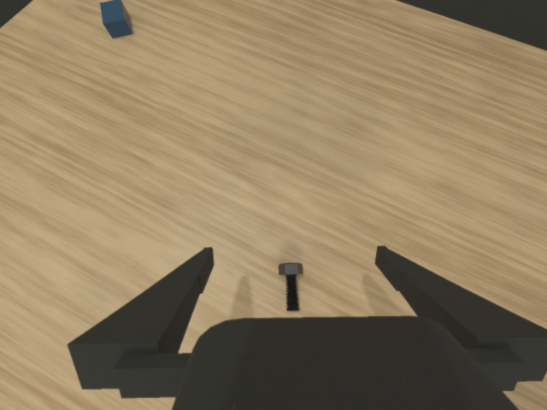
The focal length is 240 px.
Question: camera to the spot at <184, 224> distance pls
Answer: 23.1 centimetres.

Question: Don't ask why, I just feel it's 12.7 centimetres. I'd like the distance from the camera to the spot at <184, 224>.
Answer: 23.1 centimetres.

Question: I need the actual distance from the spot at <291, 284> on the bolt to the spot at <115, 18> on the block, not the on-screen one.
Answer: 36.6 centimetres.

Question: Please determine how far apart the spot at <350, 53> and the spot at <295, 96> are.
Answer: 9.9 centimetres.

